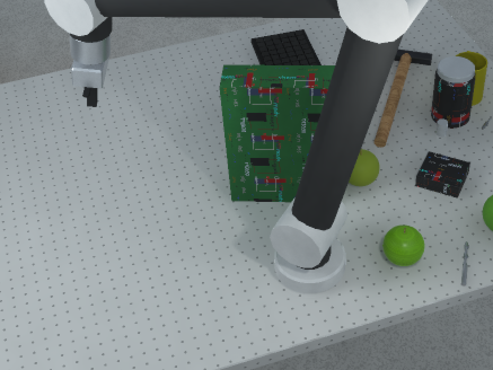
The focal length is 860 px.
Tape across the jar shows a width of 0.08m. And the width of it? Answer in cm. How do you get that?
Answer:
True span ≈ 8.0 cm (given)
No estimate is needed, so the answer is 8.0 cm.
